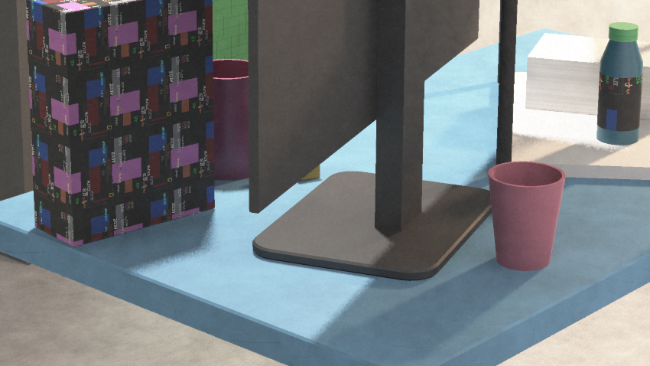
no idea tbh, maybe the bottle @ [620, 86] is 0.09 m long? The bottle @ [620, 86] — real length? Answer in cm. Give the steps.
Distance from the camera ≈ 181.6 cm
Edges: (617, 145), (623, 22)
Size in pixels = √((623 - 617)² + (145 - 22)²) = 123 px
Focal length ≈ 1790 px
Physical size = distance from the camera × size in pixels / focal length = 181.6 × 123 / 1790 = 12.5 cm
